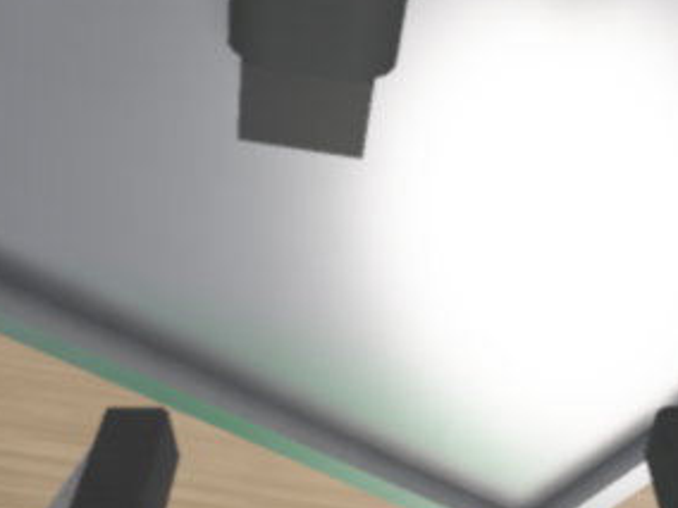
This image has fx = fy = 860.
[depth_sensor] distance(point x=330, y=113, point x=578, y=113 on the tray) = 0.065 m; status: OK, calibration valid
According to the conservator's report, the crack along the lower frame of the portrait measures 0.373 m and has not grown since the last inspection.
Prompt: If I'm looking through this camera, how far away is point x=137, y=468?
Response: 0.149 m

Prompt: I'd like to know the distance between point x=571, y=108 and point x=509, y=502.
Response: 0.167 m

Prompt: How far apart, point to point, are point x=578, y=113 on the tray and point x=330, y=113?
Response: 0.065 m

